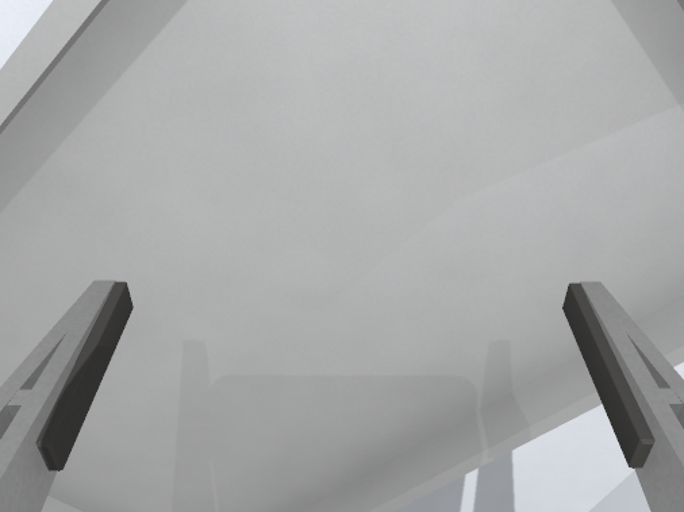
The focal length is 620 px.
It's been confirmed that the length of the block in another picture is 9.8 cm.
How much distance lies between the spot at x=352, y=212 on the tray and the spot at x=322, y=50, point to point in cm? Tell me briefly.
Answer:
The distance is about 4.4 cm.
